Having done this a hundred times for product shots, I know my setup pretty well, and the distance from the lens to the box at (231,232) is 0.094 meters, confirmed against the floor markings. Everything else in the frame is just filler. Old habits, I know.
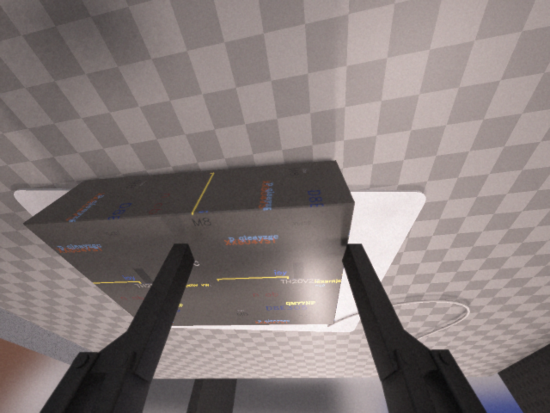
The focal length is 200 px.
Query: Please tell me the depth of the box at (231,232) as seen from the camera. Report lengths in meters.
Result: 0.094
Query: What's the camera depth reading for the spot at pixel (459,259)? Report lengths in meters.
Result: 0.165
